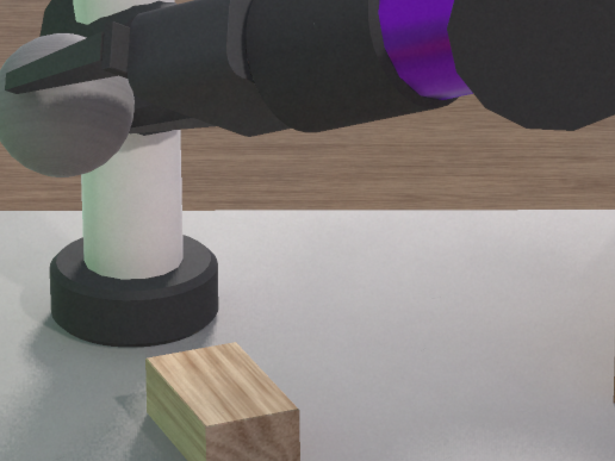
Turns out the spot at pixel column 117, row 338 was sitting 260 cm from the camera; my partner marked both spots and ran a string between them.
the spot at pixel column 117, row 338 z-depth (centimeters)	260
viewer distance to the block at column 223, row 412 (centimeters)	241
